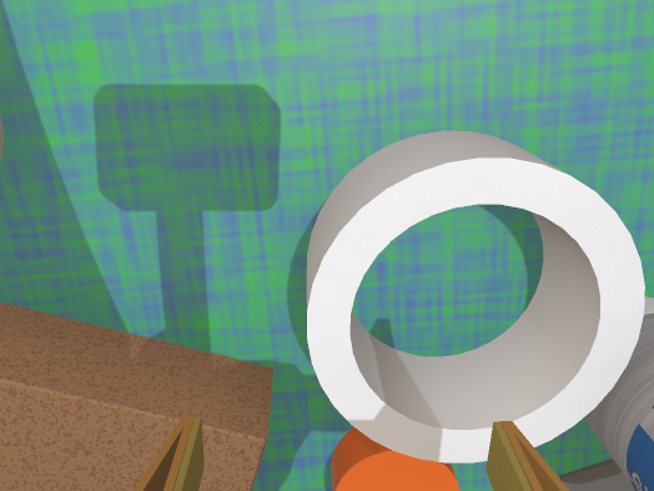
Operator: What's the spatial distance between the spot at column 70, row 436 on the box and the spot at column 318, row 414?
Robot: 98 mm
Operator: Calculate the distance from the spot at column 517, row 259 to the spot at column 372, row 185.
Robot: 78 mm
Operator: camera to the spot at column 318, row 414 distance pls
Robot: 253 mm
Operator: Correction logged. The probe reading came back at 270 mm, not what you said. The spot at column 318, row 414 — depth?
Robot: 270 mm
